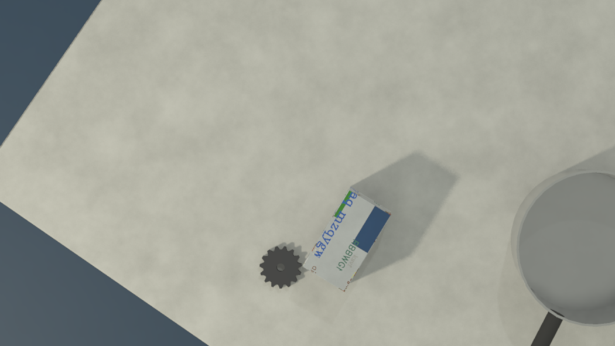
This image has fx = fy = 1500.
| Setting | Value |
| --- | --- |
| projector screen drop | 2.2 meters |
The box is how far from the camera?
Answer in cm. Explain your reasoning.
Real size ≈ 6.4 cm
Endpoints: (326, 226), (368, 252)
Size in pixels = √((368 - 326)² + (252 - 226)²) = 49 px
Distance = focal length · real size / size in pixels = 1500 · 6.4 / 49 = 195.9 cm
